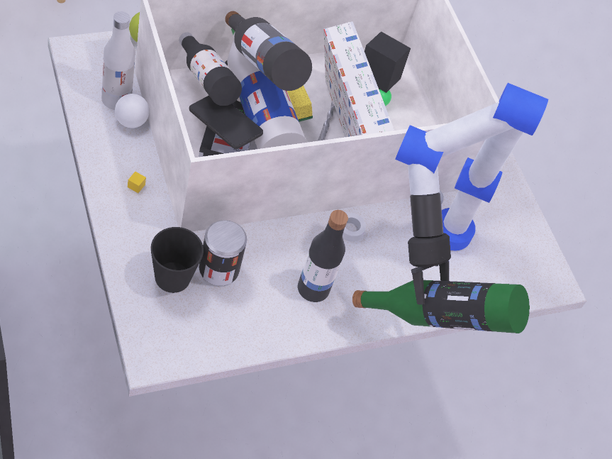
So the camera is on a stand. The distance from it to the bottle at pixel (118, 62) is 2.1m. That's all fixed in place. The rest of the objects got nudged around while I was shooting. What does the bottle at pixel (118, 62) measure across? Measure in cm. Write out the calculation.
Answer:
Depth ≈ 210.0 cm, as given
Edge pixels: (103, 59), (134, 61)
Size in the image = √((134 − 103)² + (61 − 59)²) = 31 px
Focal length ≈ 1110 px
Real size = depth × size in the image / focal length = 210.0 × 31 / 1110 = 5.9 cm
